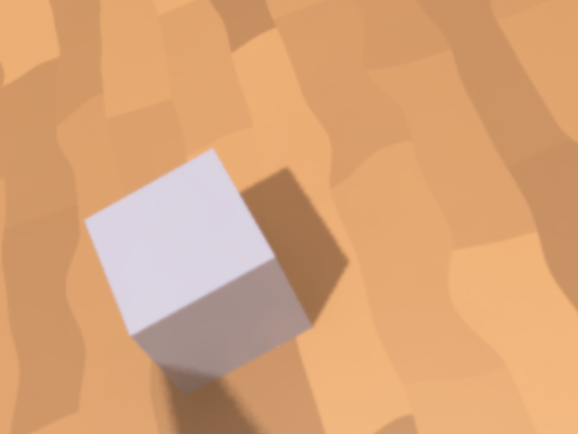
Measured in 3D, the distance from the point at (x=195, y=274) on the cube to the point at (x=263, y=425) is 3.2 cm.
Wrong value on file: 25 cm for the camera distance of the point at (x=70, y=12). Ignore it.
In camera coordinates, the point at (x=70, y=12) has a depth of 23.5 cm.
